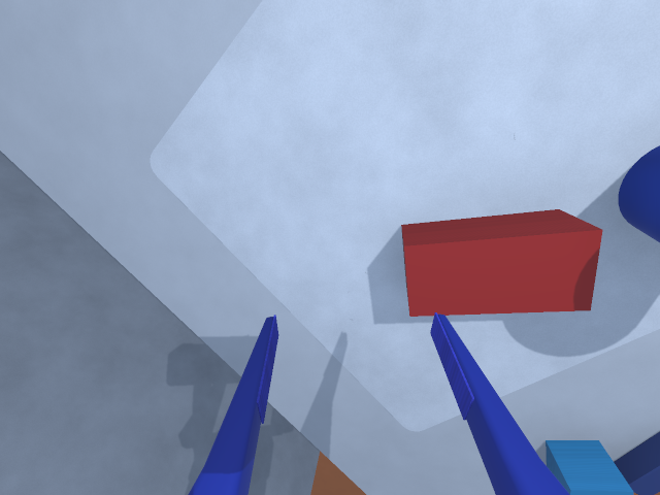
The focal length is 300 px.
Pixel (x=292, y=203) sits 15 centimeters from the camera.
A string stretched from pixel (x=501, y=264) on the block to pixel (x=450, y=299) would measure 2.3 centimeters.
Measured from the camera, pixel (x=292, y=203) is 15 centimeters away.
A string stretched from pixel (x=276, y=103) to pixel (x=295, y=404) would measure 18.1 centimeters.
